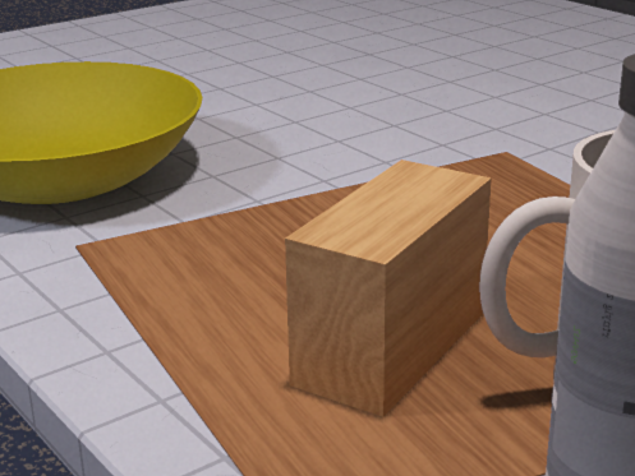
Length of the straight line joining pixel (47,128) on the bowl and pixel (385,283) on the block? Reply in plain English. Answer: The segment joining pixel (47,128) on the bowl and pixel (385,283) on the block has a length of 15.2in.
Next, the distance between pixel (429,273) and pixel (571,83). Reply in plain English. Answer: The direct distance between pixel (429,273) and pixel (571,83) works out to 17.2in.
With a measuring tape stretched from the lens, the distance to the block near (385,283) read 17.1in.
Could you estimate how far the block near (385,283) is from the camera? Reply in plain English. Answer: In camera coordinates, the block near (385,283) has a depth of 17.1in.
